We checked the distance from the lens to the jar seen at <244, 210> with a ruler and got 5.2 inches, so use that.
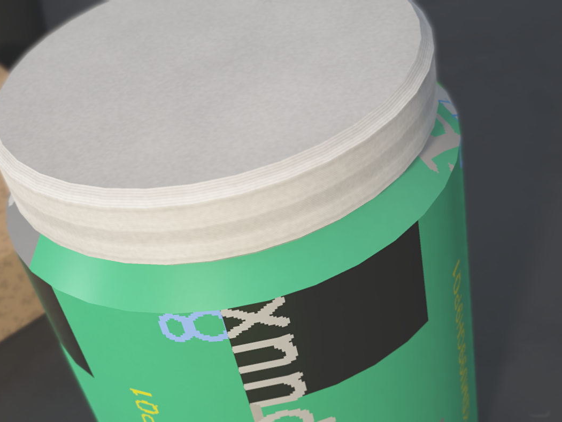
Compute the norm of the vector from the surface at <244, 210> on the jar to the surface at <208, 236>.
0.3 inches
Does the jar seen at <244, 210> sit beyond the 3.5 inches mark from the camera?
Yep
